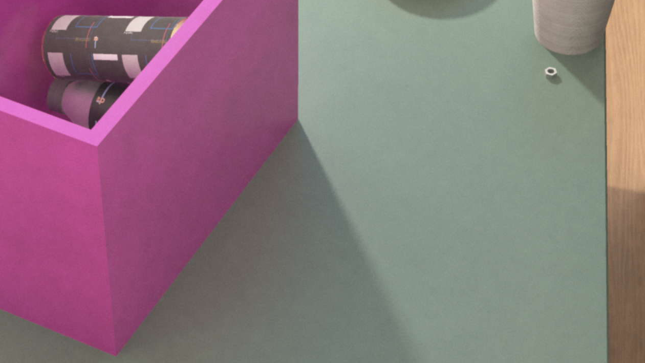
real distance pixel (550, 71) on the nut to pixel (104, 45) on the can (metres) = 0.41
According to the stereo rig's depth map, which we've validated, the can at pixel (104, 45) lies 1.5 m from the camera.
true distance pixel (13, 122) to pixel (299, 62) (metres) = 0.39
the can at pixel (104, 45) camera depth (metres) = 1.5
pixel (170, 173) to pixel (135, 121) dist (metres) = 0.09
